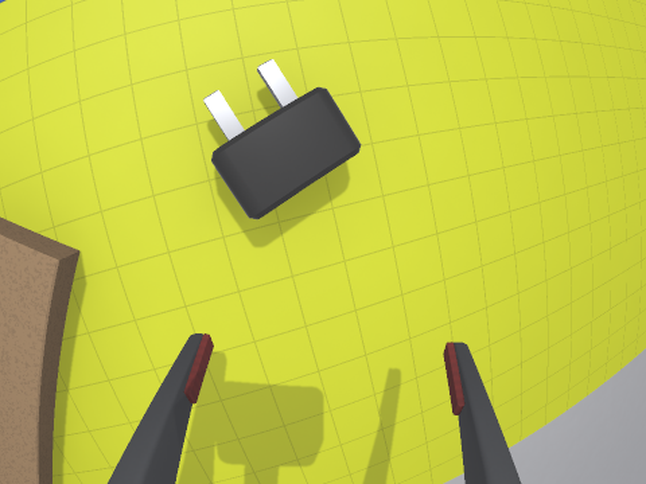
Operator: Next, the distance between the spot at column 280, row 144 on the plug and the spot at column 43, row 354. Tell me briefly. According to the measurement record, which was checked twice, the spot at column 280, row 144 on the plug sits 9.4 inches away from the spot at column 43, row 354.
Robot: 9.4 inches
